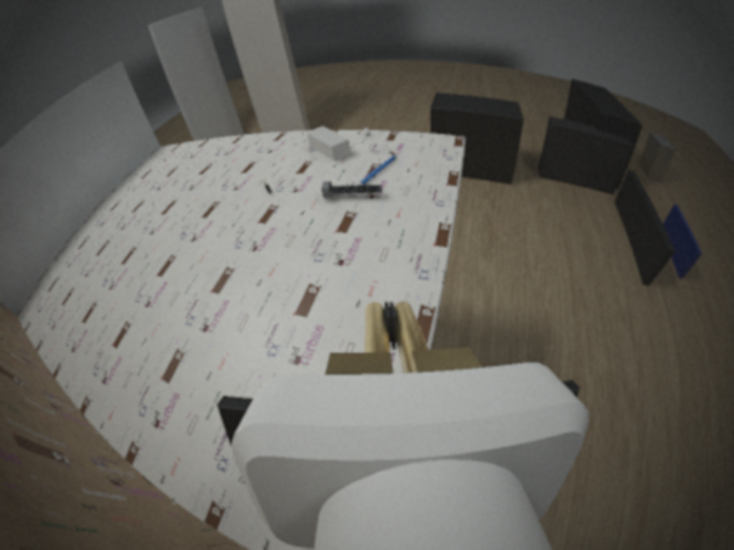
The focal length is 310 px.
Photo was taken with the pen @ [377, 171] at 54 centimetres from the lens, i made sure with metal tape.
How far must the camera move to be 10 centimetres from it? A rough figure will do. 44 centimetres
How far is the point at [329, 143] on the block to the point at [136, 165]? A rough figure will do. Around 79 centimetres
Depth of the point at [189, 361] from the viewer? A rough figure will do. Around 35 centimetres
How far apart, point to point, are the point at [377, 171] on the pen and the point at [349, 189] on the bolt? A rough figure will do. Around 8 centimetres
